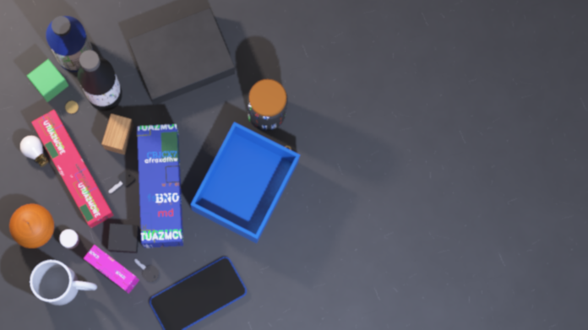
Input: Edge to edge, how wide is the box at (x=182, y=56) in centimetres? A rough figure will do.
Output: 15
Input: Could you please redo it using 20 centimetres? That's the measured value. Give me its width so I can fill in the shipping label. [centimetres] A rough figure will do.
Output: 20
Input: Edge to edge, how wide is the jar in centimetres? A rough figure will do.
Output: 8
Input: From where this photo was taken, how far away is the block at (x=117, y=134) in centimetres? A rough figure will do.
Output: 269
